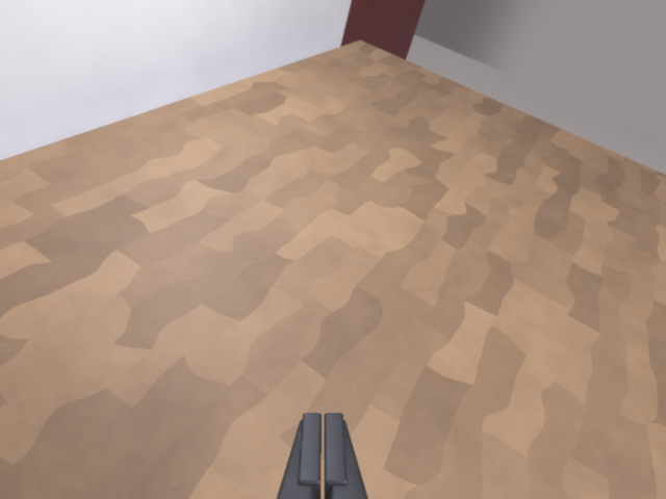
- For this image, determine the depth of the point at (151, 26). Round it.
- 60 cm
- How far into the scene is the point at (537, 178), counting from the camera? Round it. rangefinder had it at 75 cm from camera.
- 75 cm
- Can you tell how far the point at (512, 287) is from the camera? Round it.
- 53 cm
